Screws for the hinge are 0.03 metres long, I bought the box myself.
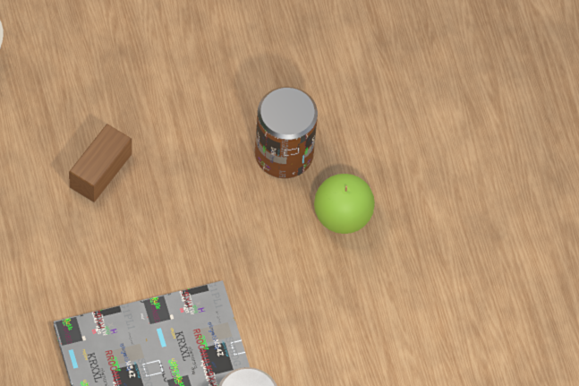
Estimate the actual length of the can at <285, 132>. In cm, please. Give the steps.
Depth ≈ 463.4 cm
Endpoints: (283, 178), (289, 86)
Apparent size = √((289 − 283)² + (178 − 86)²) = 92 px
Focal length ≈ 3750 px
Actual size = depth × apparent size ÷ focal length = 463.4 × 92 ÷ 3750 = 11.4 cm
